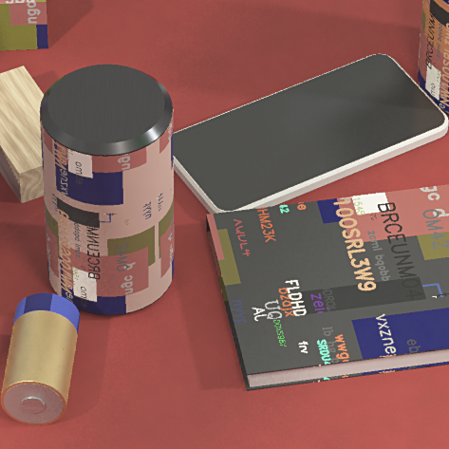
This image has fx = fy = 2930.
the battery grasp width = 0.03m
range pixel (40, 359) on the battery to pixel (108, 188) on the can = 0.09m
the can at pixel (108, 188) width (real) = 0.06m
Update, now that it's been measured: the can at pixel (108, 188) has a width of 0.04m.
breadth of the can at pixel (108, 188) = 0.04m
